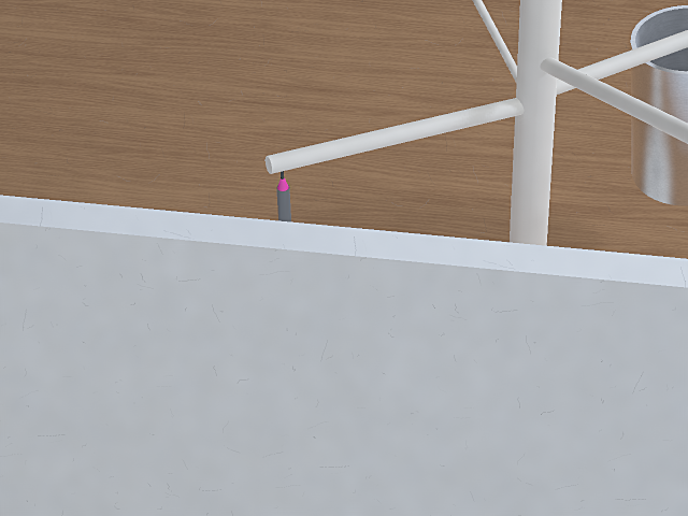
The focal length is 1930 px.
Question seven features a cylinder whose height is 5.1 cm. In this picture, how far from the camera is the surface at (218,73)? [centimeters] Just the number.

152.4

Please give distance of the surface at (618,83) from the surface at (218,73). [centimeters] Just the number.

31.4

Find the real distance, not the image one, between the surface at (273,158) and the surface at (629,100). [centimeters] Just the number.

20.8

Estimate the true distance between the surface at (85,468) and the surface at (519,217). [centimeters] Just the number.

34

